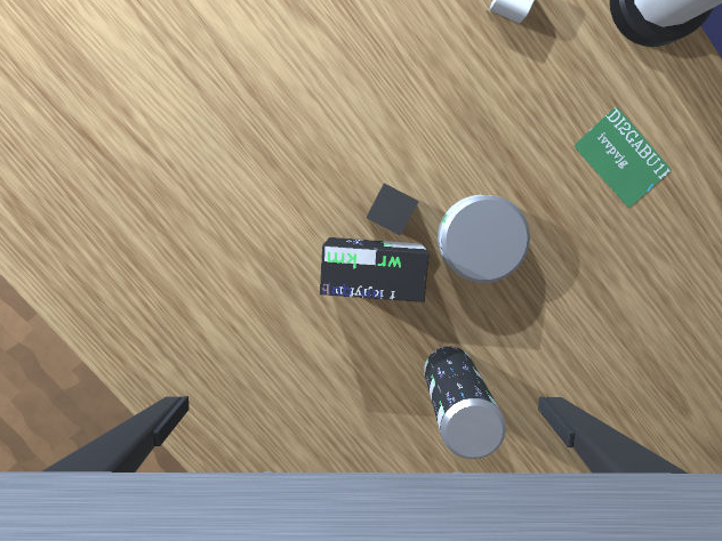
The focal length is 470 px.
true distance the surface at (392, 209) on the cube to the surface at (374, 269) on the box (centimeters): 6
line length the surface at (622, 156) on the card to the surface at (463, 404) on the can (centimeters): 30
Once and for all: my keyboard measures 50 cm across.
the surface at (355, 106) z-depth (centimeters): 46
